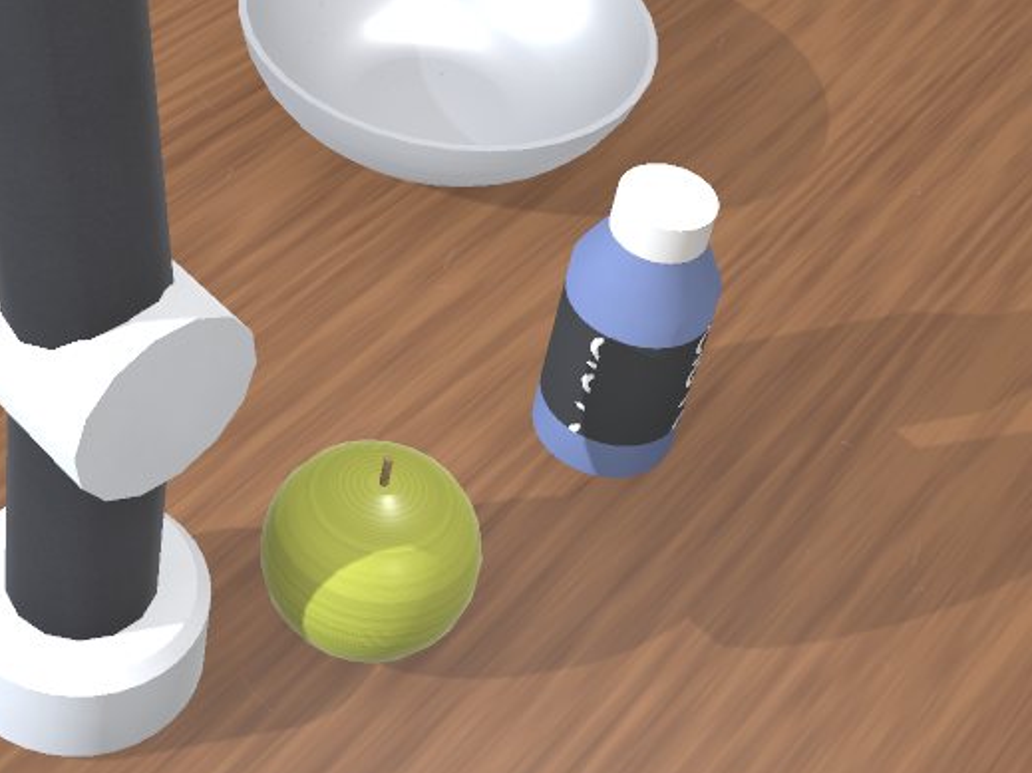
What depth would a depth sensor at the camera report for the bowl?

The range from the camera to the bowl is 807 mm.

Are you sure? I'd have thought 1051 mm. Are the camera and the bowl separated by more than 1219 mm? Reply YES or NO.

NO.

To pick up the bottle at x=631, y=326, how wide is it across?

Width-wise, the bottle at x=631, y=326 comes in at 45 mm.

